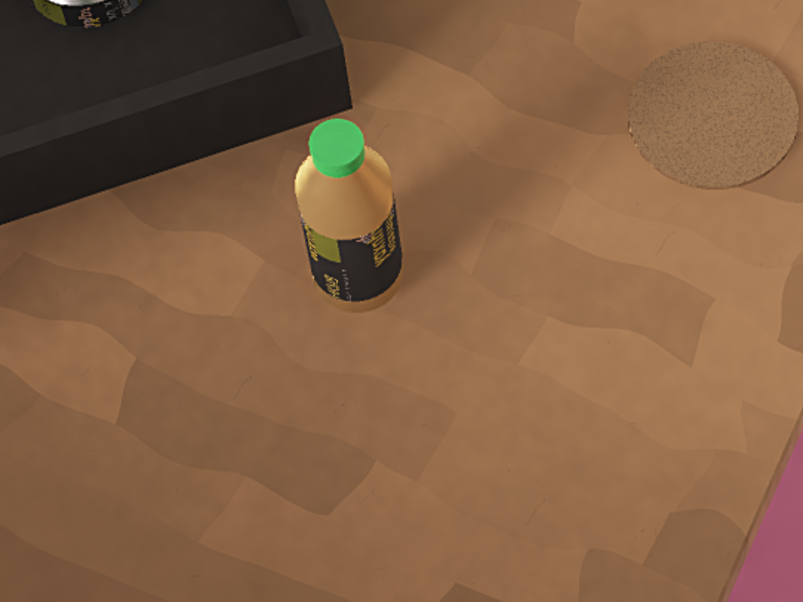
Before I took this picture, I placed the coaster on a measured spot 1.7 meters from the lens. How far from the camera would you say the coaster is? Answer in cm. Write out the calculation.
Distance from the camera ≈ 170.0 cm (your figure)
No estimate is needed, so the answer is 170.0 cm.
